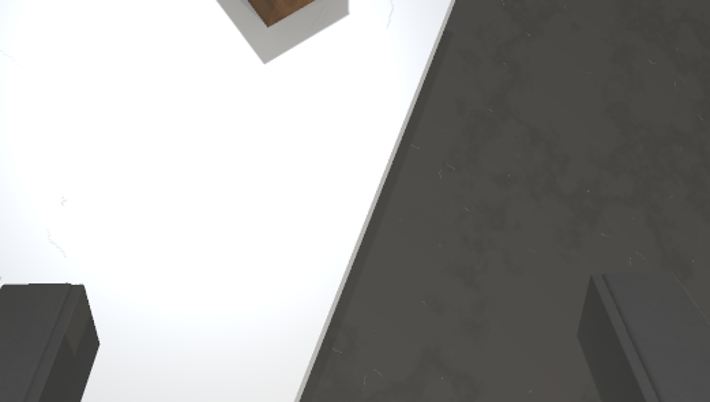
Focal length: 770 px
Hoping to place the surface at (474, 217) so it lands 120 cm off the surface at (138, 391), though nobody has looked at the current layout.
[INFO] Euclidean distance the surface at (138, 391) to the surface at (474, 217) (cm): 75
